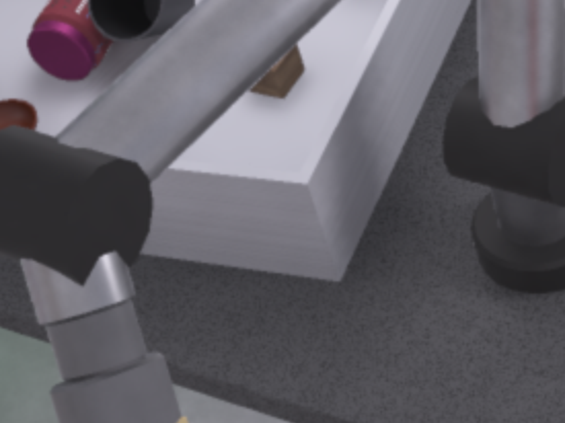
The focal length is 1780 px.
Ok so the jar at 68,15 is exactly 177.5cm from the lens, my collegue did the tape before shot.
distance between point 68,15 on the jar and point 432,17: 36.9cm
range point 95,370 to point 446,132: 41.3cm
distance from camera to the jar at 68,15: 177.5cm
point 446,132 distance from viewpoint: 141.9cm
